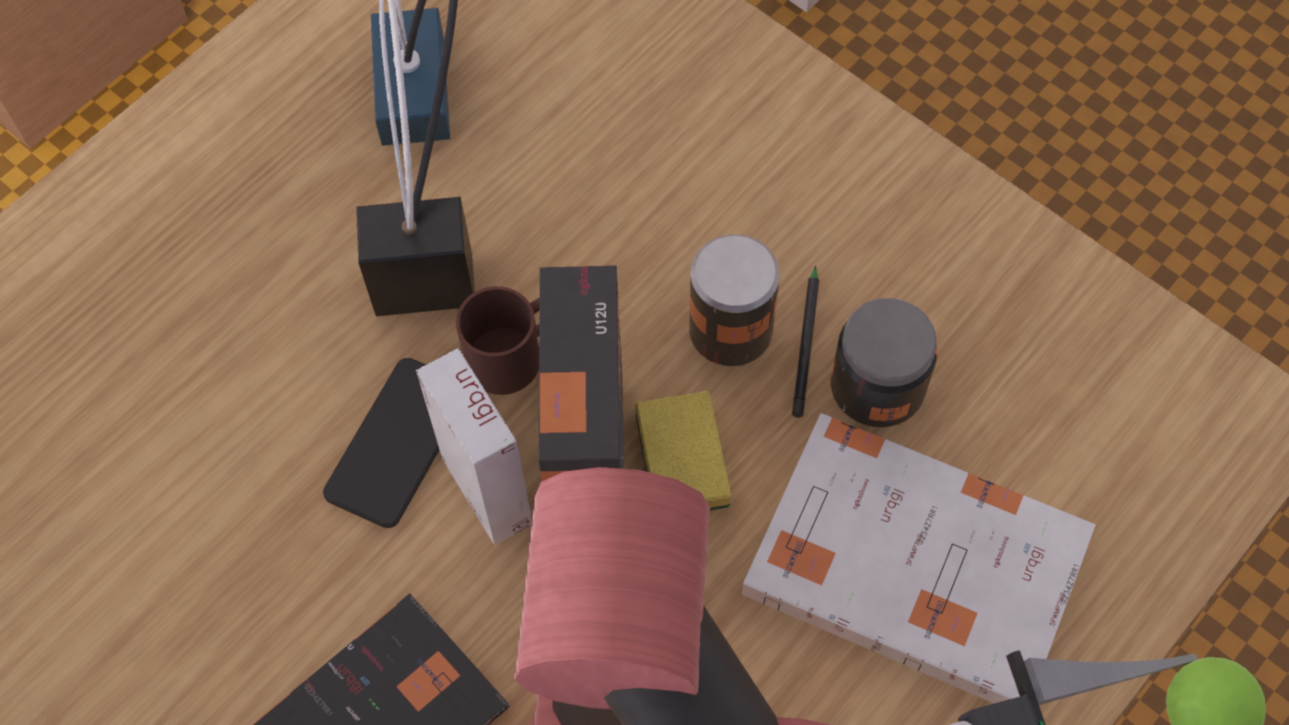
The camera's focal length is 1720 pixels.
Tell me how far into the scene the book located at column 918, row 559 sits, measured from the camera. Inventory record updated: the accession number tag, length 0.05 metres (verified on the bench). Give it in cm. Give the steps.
True size: about 24.2 cm
Endpoints: (781, 500), (1060, 620)
Apparent size = sqrt((1060 - 781)^2 + (620 - 500)^2) = 304 px
Depth = focal length * true size / apparent size = 1720 * 24.2 / 304 = 136.9 cm
